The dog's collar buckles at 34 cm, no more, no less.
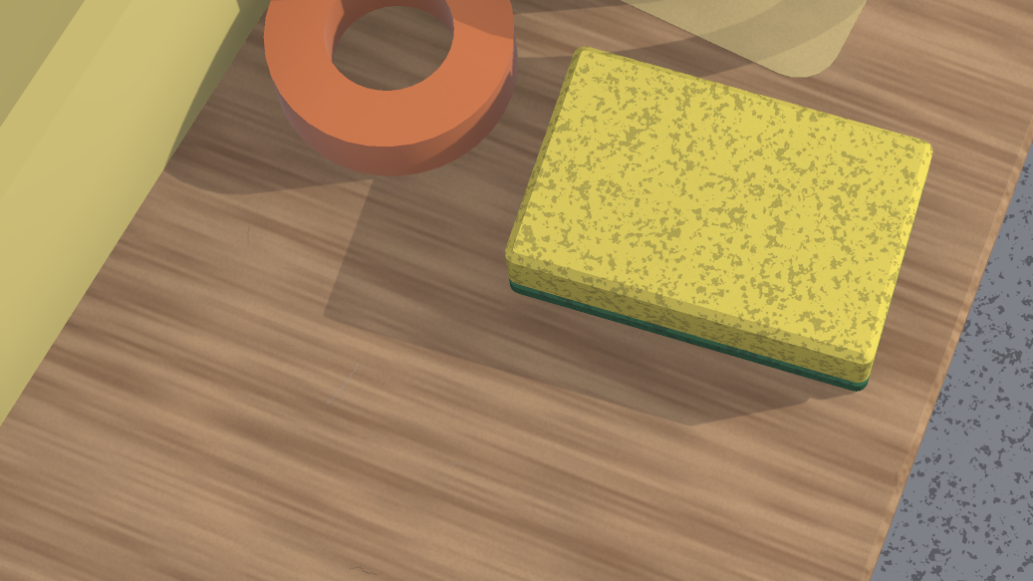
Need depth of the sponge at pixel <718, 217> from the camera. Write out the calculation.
Real span ≈ 6.2 cm
Edge pixels: (679, 340), (751, 92)
Span in the image = sqrt((751 - 679)^2 + (340 - 92)^2) = 258 px
Focal length ≈ 2610 px
Depth = focal length * real span / span in the image = 2610 * 6.2 / 258 = 62.7 cm
